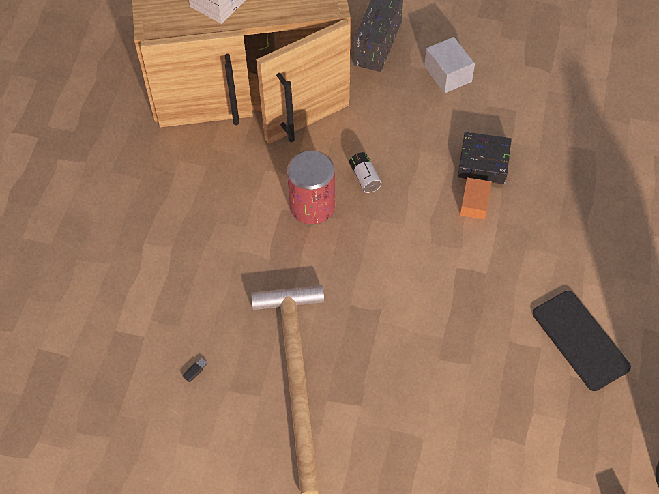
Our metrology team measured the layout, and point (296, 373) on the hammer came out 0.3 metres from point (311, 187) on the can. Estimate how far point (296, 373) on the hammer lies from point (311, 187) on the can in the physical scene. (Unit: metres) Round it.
0.3 metres
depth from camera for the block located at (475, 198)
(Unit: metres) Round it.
1.8 metres
